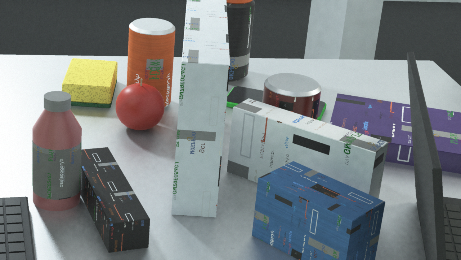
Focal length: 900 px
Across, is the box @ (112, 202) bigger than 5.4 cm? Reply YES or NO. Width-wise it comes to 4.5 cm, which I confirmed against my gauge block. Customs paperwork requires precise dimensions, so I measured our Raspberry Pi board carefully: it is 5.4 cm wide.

NO

